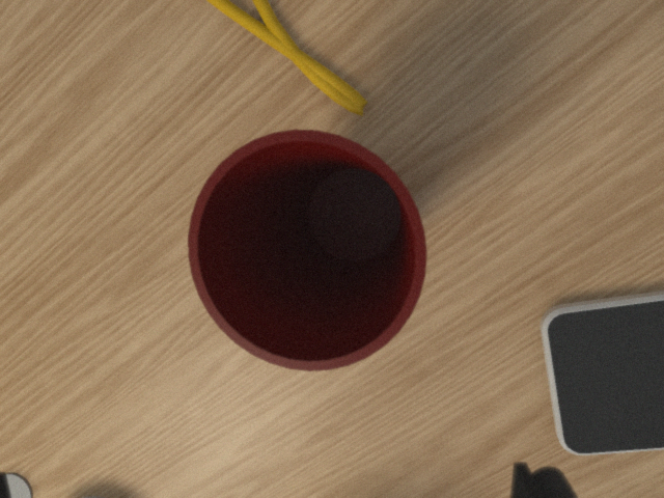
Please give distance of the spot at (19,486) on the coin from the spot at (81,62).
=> about 0.24m
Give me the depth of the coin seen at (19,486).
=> about 0.305m
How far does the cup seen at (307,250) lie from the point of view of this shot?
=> about 0.228m
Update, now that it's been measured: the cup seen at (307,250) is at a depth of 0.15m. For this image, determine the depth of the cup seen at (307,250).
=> 0.15m
